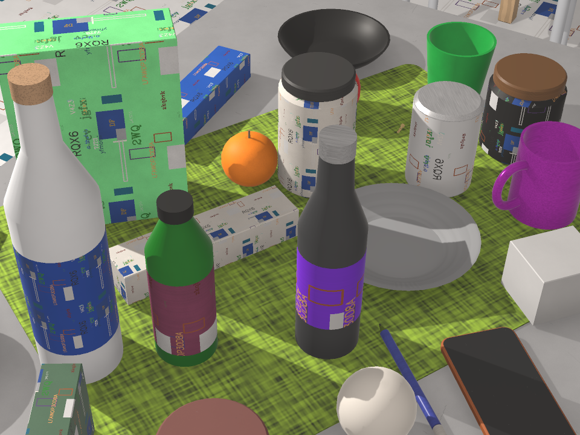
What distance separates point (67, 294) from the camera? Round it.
0.78 m
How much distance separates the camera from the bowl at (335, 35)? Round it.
1.31 m
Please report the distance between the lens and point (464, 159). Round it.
1.03 m
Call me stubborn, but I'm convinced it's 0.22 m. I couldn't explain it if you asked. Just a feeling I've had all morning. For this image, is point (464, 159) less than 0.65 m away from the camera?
no
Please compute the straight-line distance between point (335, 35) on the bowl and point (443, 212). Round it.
0.4 m
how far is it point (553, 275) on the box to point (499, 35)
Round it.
0.54 m
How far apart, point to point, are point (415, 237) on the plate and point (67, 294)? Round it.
0.39 m
